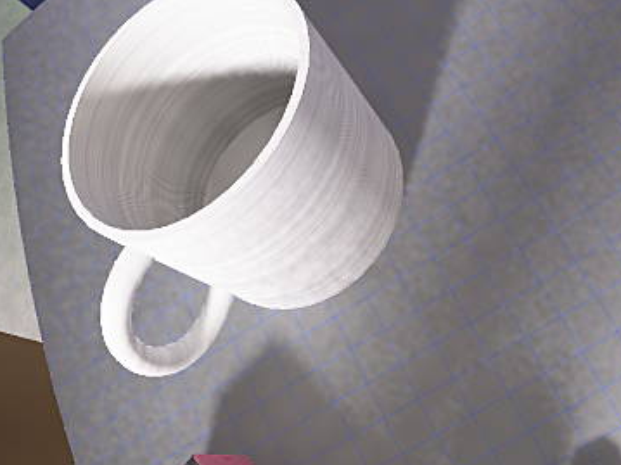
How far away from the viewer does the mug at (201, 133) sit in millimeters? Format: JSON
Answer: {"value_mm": 270}
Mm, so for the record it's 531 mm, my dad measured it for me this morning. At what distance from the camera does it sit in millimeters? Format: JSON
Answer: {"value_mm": 531}
